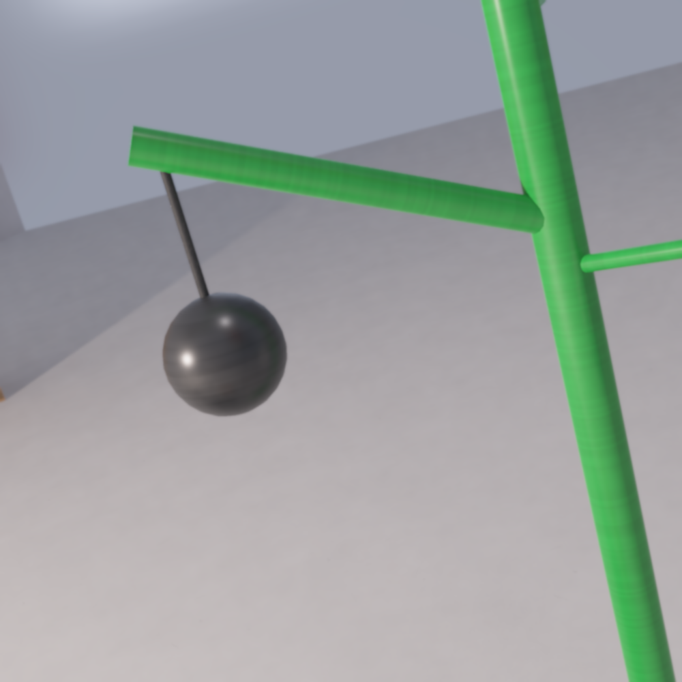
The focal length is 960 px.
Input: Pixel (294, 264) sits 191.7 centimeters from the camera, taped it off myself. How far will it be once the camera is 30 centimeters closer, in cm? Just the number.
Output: 161.7
